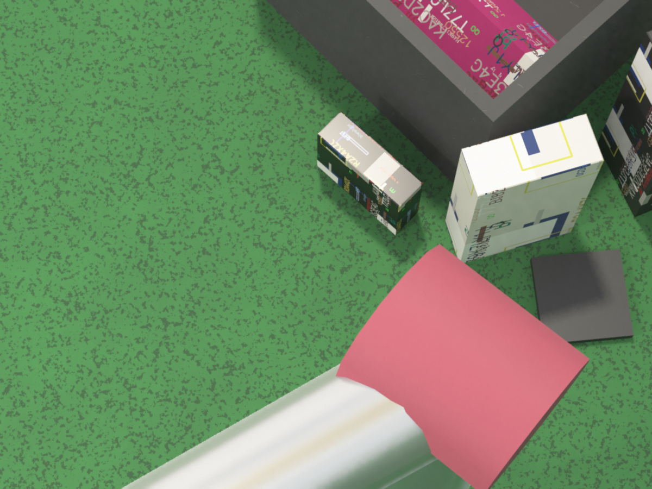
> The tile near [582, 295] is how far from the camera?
1275 millimetres
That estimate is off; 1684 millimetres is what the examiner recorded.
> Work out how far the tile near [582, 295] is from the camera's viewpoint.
1684 millimetres
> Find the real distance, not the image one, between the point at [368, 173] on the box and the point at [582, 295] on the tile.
261 millimetres
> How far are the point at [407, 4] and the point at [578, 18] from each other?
218 millimetres
